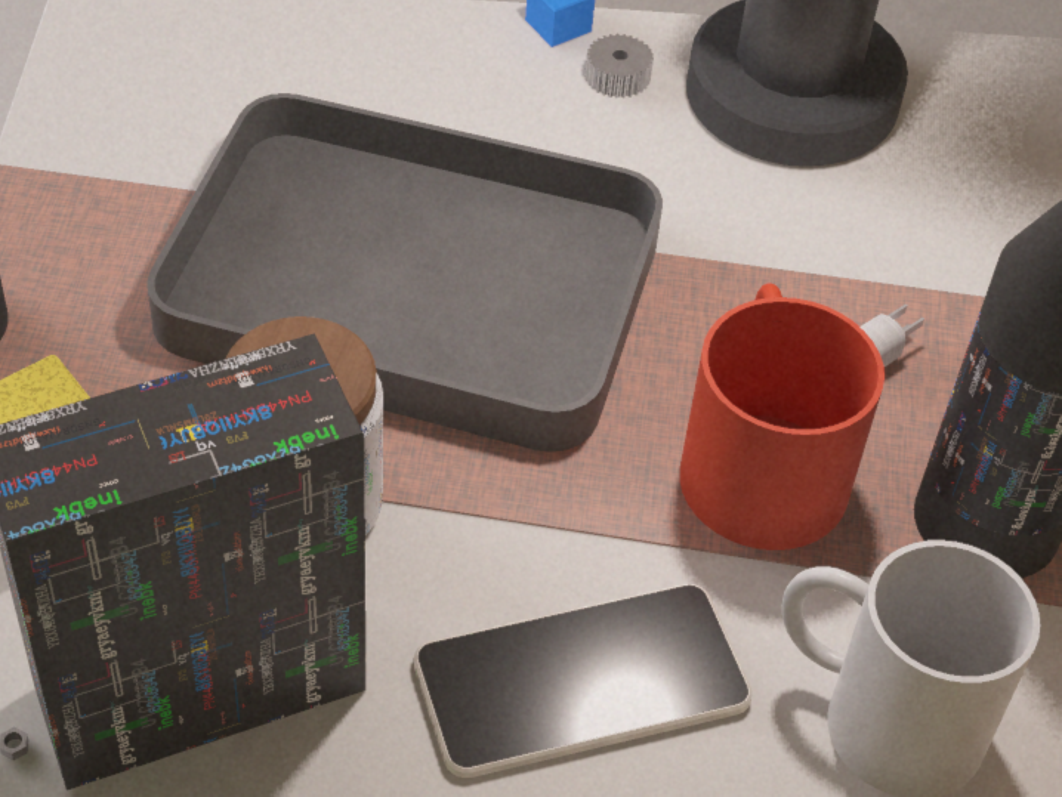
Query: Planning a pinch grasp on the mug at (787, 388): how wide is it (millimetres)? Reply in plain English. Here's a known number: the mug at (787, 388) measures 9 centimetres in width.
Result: In reality, the mug at (787, 388) is 90mm wide.
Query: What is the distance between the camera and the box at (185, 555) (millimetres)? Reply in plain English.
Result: Along the camera's viewing axis, the box at (185, 555) is 857mm out.
